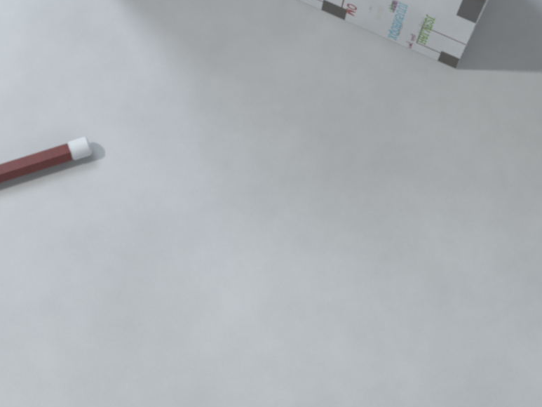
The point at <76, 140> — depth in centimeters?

59.4

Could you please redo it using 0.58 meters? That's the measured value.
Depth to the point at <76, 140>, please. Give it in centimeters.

58

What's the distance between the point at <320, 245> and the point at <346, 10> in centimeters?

12.2

